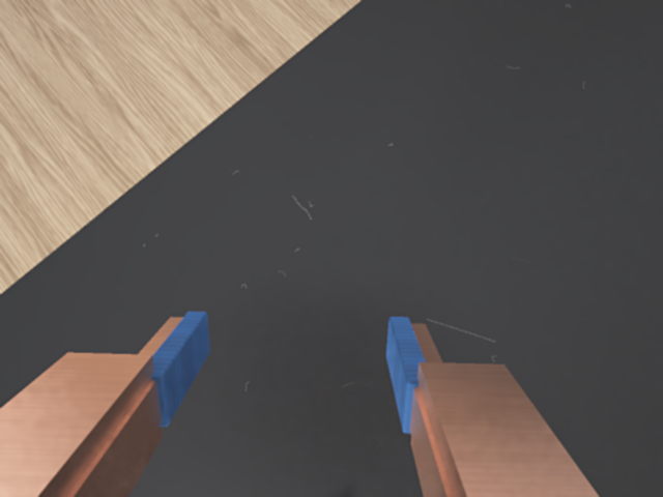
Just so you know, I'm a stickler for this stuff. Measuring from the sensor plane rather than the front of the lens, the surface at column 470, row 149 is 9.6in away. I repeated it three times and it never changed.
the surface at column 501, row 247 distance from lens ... 9.1in
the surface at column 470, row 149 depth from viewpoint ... 9.6in
